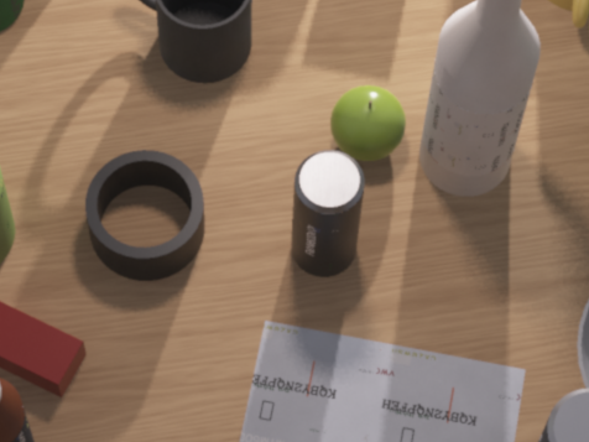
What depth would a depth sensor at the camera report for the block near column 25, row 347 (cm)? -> ~158 centimeters
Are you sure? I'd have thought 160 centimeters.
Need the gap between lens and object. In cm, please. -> ~158 centimeters
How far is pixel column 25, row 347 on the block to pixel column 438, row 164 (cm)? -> ~36 centimeters
